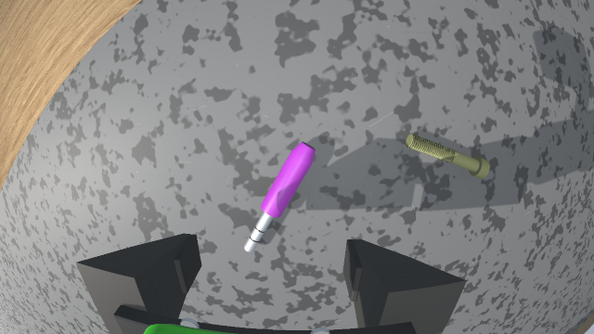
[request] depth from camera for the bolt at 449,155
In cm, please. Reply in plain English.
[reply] 12.6 cm, roughly.
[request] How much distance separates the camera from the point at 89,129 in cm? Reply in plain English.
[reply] The camera is 13.8 cm from the point at 89,129.
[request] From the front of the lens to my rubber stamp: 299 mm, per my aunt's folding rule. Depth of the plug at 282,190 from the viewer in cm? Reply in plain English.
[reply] Estimated at 13 cm.
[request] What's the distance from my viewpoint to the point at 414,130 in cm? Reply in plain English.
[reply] Around 13.3 cm.
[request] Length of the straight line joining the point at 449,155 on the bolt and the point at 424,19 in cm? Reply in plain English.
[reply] Estimated: 7.8 cm.
